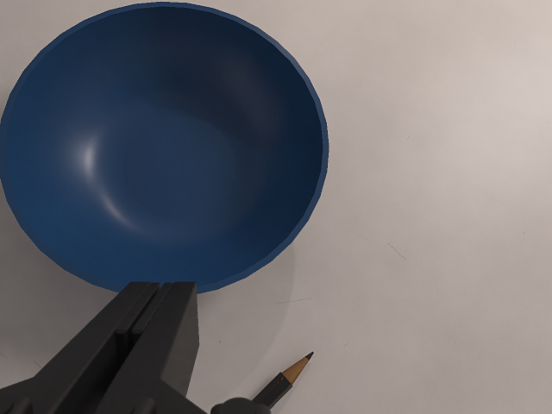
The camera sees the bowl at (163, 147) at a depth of 22.8 centimeters.
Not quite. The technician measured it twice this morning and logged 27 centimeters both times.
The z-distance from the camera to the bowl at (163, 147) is 27 centimeters.
